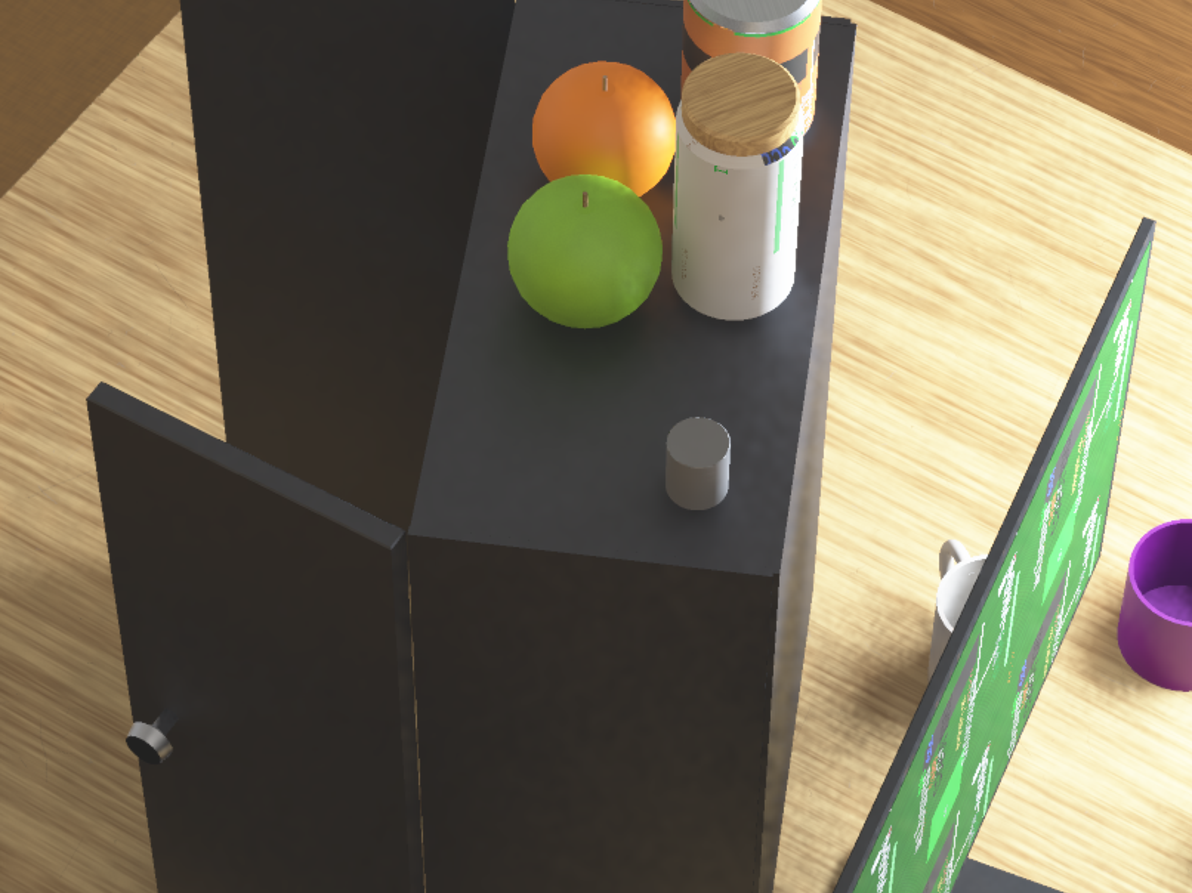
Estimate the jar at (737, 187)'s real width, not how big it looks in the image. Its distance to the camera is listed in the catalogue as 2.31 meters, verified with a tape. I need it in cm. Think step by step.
Distance = 231.0 cm, as given
Opposite edges: (674, 183), (798, 189)
Span in the image = √((798 - 674)² + (189 - 183)²) = 124 px
Focal length ≈ 4460 px
Physical span = distance × span in the image / focal length = 231.0 × 124 / 4460 = 6.4 cm
